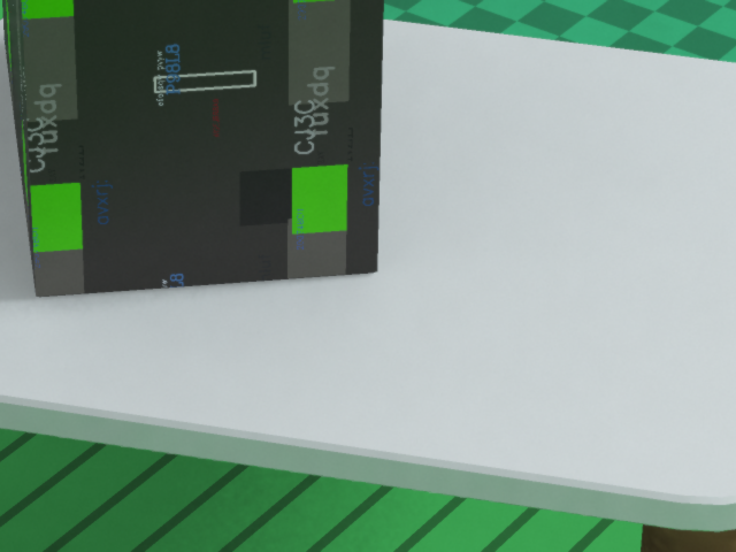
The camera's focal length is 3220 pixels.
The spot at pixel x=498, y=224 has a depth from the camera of 26 in.
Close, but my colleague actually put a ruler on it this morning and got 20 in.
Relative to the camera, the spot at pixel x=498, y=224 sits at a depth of 20 in.
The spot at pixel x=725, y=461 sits 18 in from the camera.
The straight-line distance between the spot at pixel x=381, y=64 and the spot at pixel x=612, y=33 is 65 in.
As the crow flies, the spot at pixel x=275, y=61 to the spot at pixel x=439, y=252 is 2 in.
